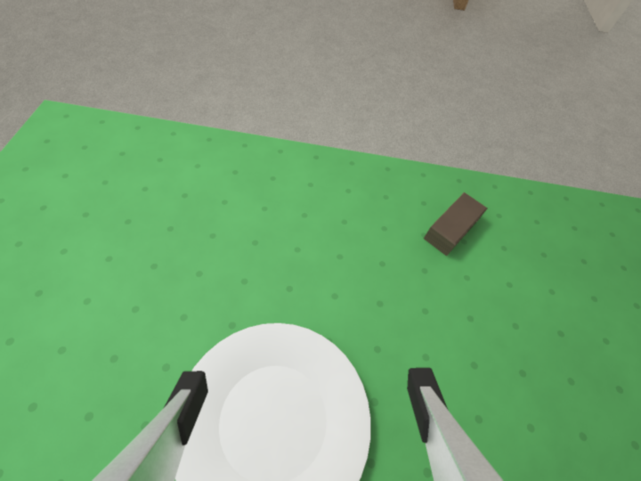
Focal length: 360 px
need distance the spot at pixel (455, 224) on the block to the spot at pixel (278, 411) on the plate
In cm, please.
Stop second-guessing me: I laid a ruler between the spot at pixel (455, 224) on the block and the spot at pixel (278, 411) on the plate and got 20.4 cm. 20.4 cm
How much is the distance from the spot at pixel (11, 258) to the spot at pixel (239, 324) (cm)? 18.7 cm
